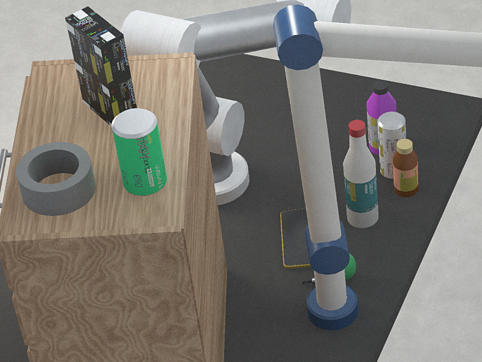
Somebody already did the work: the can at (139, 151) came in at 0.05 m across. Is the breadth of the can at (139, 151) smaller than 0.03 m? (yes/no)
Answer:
No
